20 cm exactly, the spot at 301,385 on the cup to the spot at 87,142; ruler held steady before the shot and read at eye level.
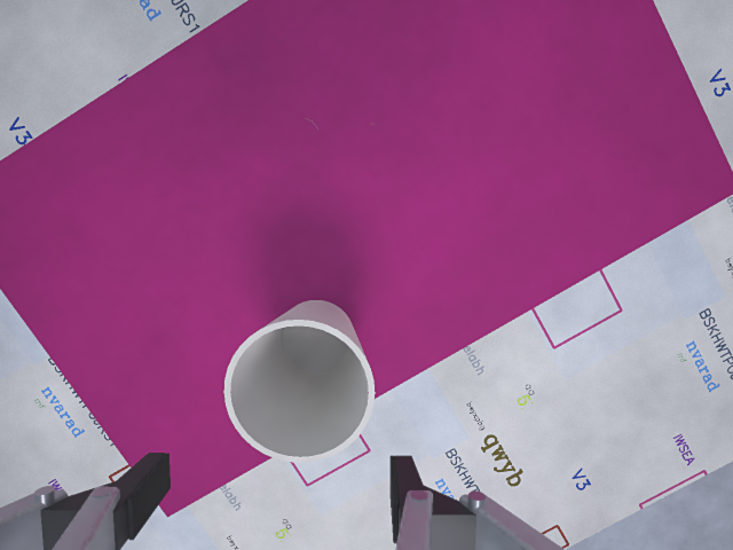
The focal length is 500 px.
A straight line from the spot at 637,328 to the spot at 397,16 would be 25.2 cm long.
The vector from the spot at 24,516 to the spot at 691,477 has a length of 39.5 cm.
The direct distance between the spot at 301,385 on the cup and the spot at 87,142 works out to 20 cm.
